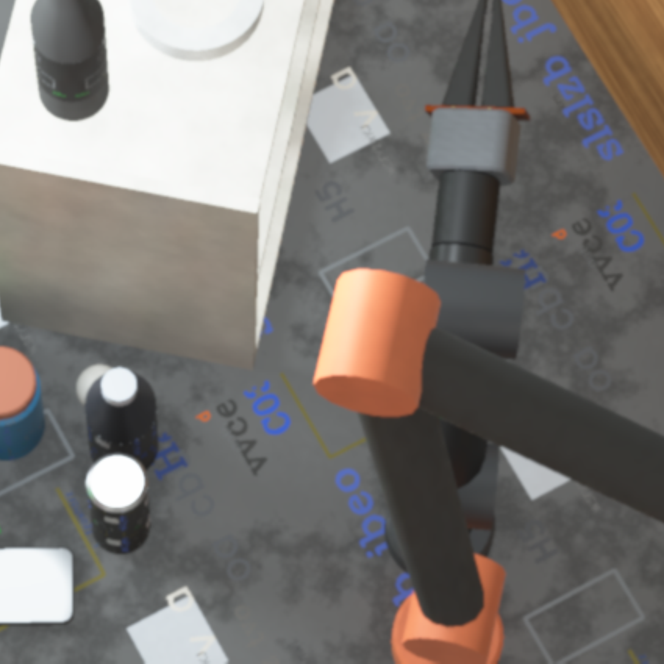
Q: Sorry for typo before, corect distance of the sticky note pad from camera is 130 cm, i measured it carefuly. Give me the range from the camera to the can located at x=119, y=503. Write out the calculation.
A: True size: about 5.2 cm
Opposite edges: (89, 504), (149, 504)
Size in the image = 149 - 89 = 60 px
Focal length: about 3520 px
Distance from the camera = focal length * true size / size in the image = 3520 * 5.2 / 60 = 305.1 cm
